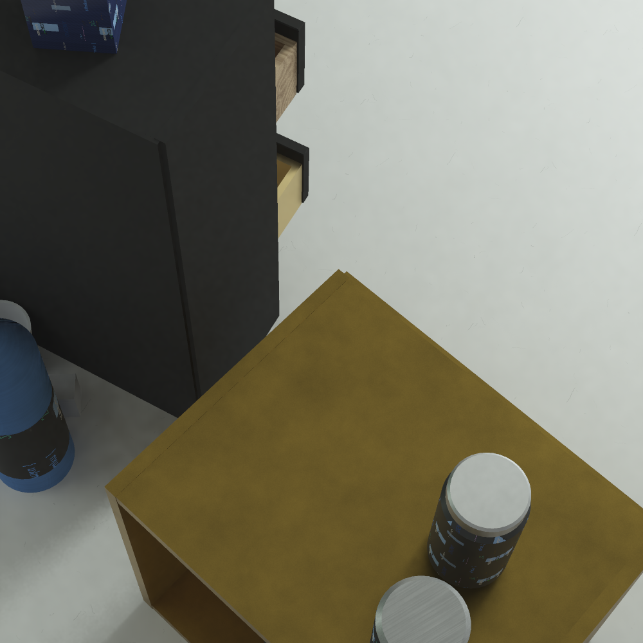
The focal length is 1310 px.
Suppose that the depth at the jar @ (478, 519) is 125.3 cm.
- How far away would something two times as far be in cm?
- 250.6 centimetres.
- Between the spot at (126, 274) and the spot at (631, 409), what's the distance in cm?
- About 82.6 centimetres.
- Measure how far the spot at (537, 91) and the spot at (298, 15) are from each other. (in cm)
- About 45 centimetres.
